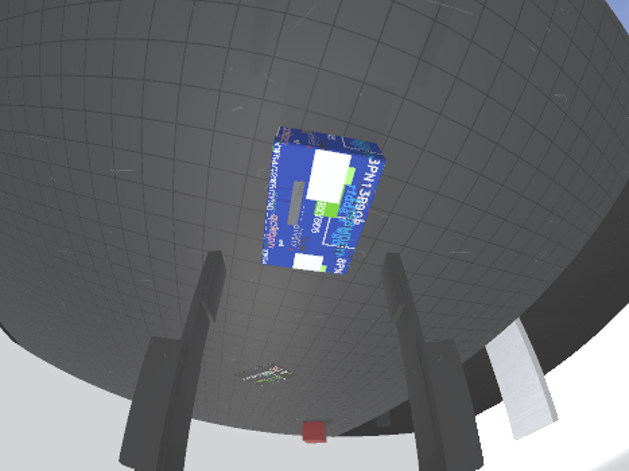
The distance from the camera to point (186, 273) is 23.8 cm.
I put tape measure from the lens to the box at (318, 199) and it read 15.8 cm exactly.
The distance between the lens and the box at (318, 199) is 15.8 cm.
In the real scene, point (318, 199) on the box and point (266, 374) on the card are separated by 32.4 cm, point to point.
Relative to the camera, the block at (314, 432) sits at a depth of 55.9 cm.
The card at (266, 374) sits 37.7 cm from the camera.
